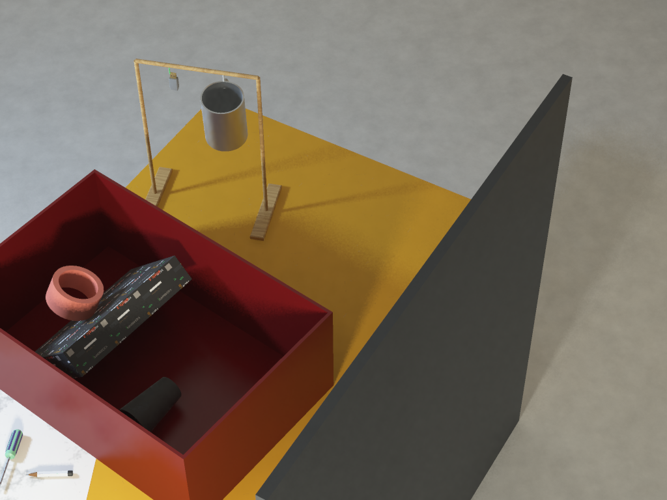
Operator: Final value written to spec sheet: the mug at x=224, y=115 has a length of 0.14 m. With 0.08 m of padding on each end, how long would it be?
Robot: 0.3 m
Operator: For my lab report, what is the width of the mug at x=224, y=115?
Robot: 0.09 m
